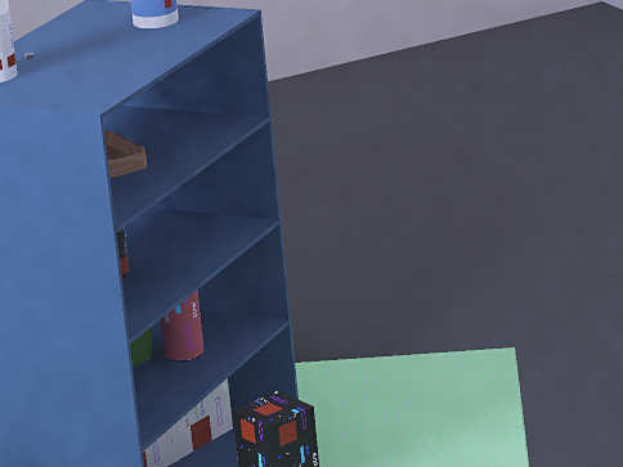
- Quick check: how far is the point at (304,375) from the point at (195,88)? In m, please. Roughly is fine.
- Around 0.5 metres.
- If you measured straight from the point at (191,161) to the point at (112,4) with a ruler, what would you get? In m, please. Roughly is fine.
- It comes to 0.3 metres.
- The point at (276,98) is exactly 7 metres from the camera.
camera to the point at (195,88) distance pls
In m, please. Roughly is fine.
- The depth is 3.5 metres.
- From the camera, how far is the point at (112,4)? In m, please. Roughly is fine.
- Depth: 3.5 metres.
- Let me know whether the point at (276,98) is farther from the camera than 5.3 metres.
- yes
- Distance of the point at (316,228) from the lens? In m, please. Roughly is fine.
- That's 6.1 metres.
